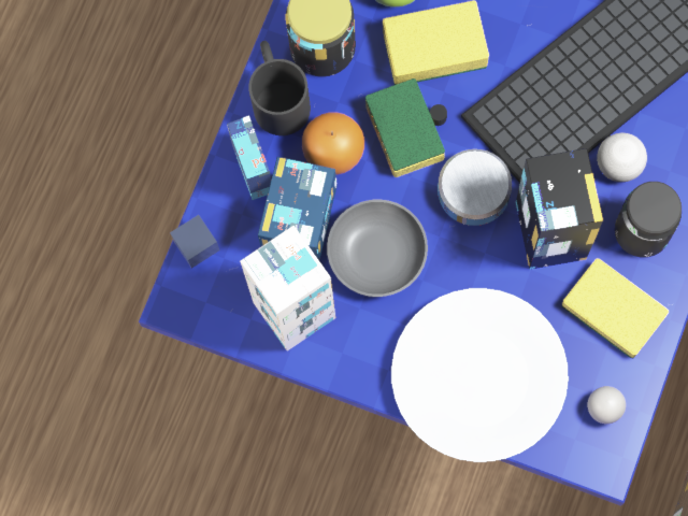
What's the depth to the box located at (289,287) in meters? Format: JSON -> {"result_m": 1.92}
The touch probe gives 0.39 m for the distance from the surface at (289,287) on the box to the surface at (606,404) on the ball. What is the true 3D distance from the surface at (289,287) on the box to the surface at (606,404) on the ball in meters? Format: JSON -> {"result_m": 0.39}
